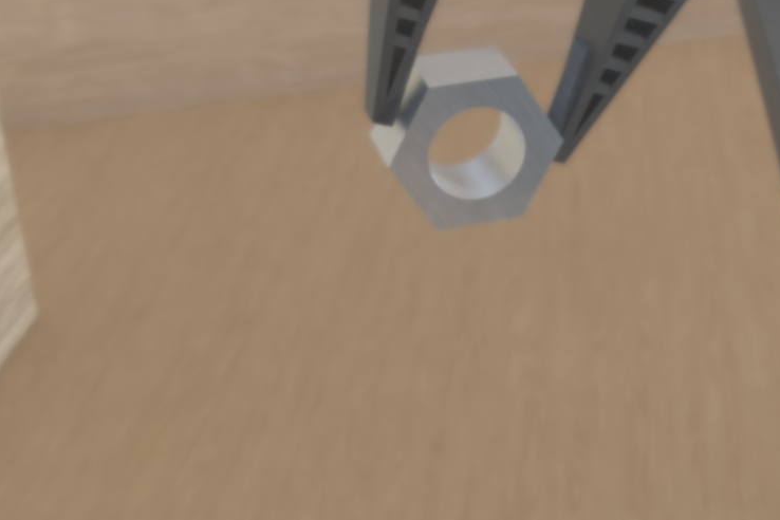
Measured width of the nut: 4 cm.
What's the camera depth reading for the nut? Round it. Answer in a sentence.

It's 43 cm away.

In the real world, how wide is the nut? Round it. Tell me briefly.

4 cm wide.

